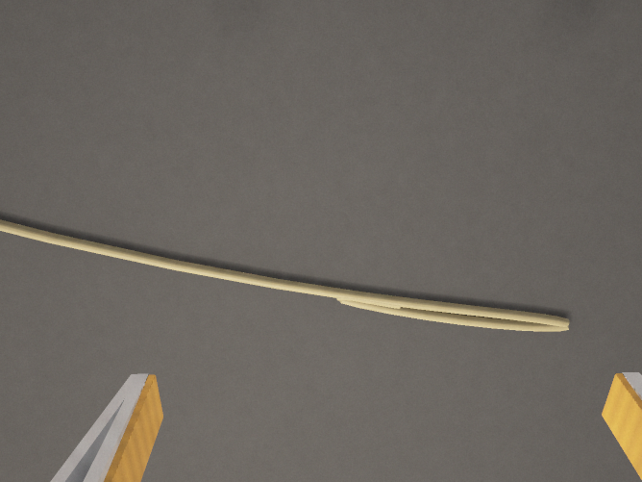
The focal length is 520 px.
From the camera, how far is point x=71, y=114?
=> ~5.7 inches.
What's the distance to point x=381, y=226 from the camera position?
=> ~6.3 inches.
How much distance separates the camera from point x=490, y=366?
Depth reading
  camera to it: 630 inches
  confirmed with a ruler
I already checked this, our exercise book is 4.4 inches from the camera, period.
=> It looks closer to 7.2 inches, so I'd double-check that 630 inches.
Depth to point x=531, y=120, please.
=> ~5.6 inches.
